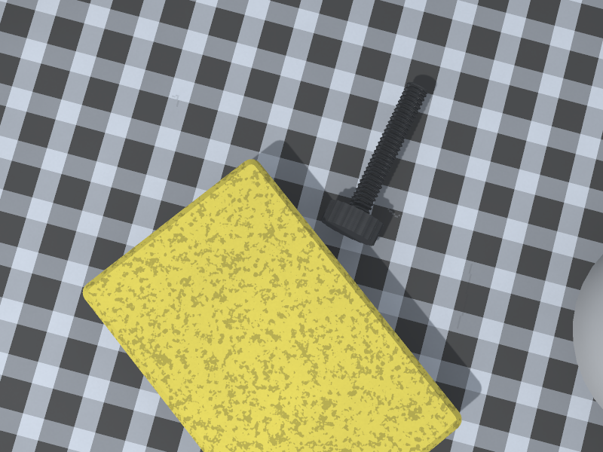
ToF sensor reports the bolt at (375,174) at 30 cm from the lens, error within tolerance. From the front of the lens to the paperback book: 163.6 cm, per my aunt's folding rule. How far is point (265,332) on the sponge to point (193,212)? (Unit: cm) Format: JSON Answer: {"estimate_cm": 3.5}
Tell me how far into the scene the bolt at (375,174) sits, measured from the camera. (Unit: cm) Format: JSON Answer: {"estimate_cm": 30}
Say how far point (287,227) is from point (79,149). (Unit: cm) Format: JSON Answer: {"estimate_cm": 6.4}
